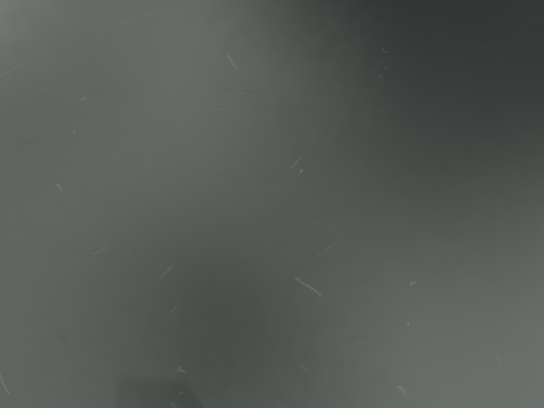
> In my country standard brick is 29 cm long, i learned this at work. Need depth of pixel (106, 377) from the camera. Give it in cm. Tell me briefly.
It's about 32 cm away.
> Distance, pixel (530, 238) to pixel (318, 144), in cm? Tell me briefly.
Just about 9.5 cm.
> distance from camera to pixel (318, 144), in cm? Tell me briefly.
Roughly 34.8 cm from the viewpoint.
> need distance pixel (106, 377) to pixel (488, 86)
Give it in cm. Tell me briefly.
It comes to 19.8 cm.
